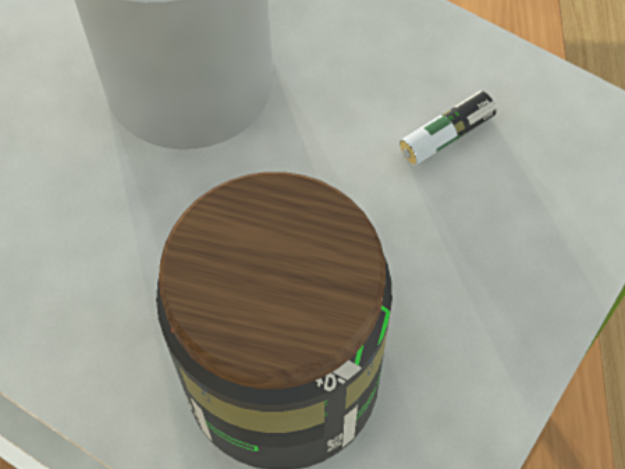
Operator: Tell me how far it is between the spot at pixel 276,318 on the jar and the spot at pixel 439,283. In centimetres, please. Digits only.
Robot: 15.1
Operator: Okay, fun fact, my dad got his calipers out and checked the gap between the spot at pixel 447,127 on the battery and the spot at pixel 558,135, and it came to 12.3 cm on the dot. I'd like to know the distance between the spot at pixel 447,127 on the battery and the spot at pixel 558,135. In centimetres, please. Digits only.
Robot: 12.3
